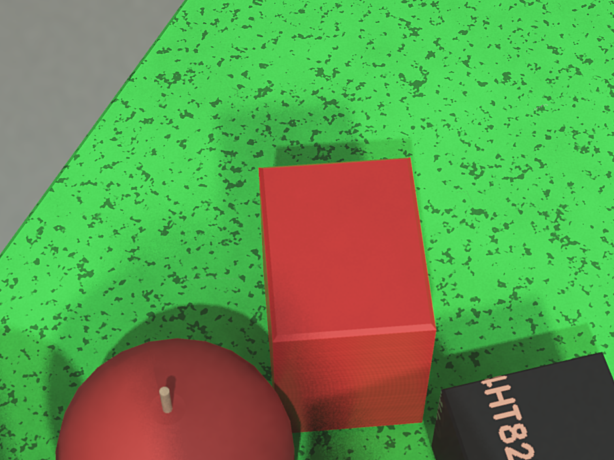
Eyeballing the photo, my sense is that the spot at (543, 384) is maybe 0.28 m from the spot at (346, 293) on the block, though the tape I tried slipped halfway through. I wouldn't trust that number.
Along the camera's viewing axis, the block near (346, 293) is 0.404 m out.
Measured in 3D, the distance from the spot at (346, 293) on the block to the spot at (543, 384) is 0.062 m.
